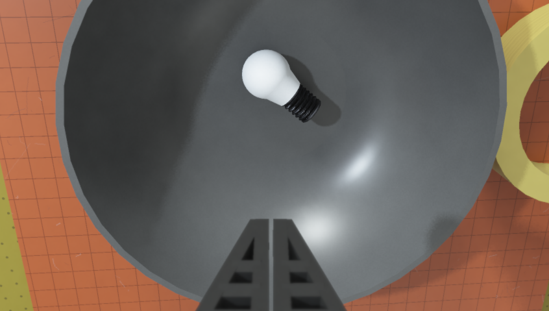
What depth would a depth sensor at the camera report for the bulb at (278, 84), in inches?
8.6
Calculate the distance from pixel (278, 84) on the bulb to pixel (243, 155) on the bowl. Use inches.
2
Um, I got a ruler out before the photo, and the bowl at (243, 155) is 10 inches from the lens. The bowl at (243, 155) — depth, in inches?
10
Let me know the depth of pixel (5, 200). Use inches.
10.2
